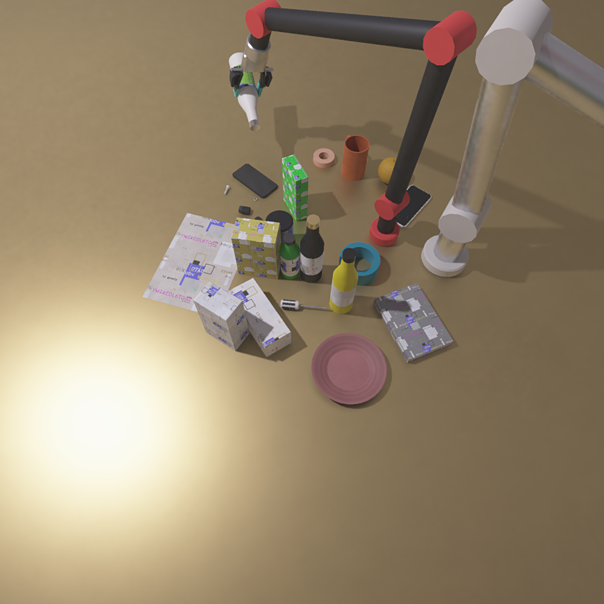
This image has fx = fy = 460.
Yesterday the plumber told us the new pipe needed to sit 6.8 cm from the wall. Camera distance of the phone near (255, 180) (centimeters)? 141.3 centimeters
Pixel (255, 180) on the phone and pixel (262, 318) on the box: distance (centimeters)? 50.6 centimeters
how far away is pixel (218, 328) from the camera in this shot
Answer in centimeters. 107.7 centimeters
